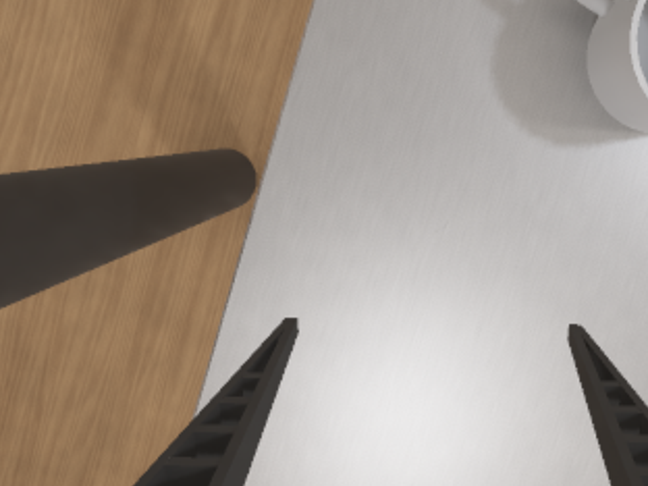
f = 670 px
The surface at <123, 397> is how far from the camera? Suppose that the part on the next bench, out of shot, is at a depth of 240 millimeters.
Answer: 1104 millimeters.
